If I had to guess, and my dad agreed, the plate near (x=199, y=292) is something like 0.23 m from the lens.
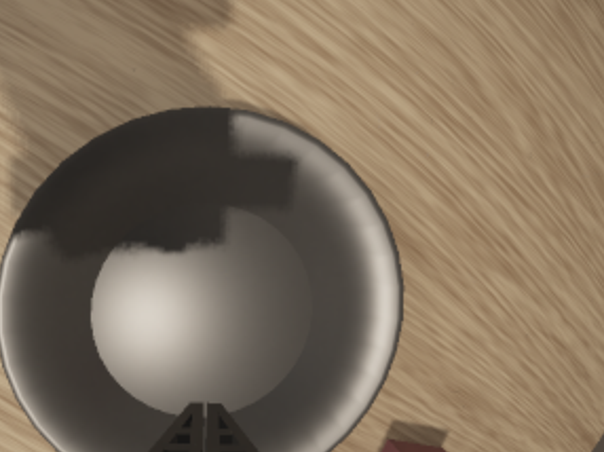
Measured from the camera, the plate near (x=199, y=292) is 0.187 m away.
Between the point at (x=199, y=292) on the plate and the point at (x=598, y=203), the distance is 0.237 m.
